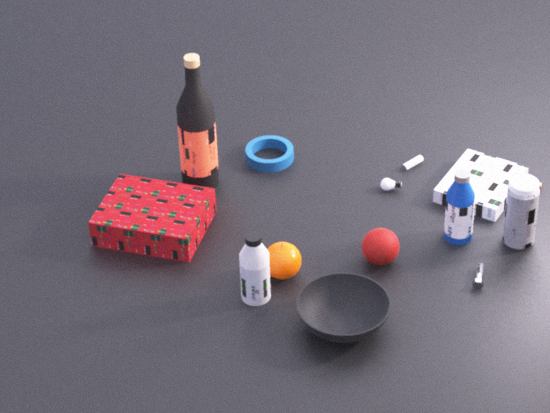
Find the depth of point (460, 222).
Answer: 8.5 feet
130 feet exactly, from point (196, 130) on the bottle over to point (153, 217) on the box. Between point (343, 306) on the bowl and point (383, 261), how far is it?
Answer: 0.4 feet
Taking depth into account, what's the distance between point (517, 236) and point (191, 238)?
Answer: 2 feet
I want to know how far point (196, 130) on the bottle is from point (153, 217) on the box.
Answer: Roughly 0.7 feet. The 130 feet figure must have the wrong number or unit.
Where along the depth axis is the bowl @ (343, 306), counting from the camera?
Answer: 8.1 feet
